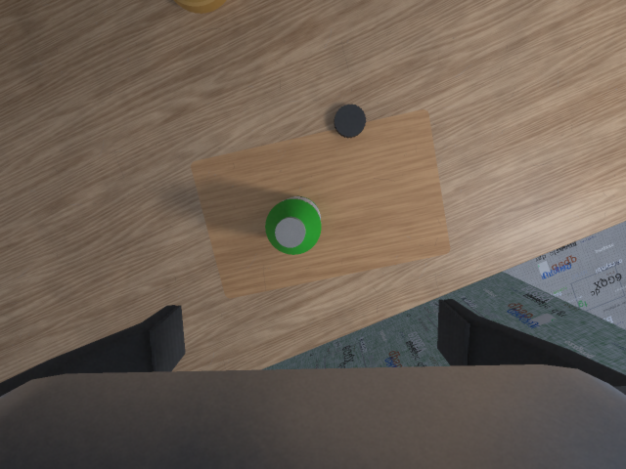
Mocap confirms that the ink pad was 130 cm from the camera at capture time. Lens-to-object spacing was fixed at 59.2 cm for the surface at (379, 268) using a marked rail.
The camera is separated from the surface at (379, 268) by 59.2 cm.
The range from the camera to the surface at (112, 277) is 60.2 cm.
